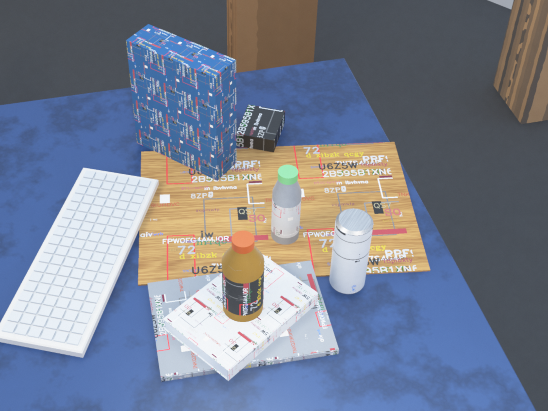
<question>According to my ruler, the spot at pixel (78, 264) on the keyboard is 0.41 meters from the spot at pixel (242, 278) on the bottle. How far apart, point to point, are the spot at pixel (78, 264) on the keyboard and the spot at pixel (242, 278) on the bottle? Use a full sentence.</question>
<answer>The spot at pixel (78, 264) on the keyboard and the spot at pixel (242, 278) on the bottle are 0.41 meters apart.</answer>
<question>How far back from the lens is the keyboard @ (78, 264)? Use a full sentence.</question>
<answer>The scene depth at the keyboard @ (78, 264) is 1.86 meters.</answer>
